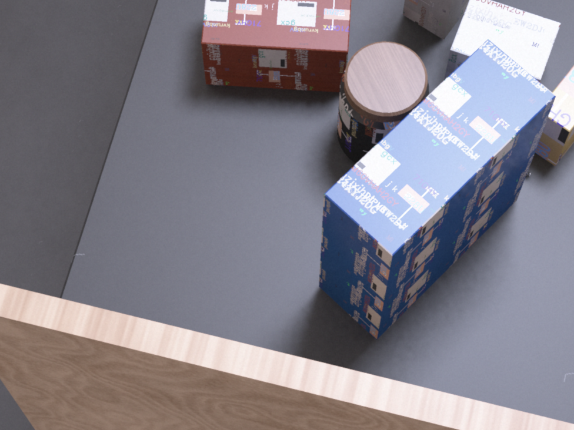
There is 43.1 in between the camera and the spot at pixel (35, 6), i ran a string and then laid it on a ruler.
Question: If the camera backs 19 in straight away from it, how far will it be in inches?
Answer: 62.1

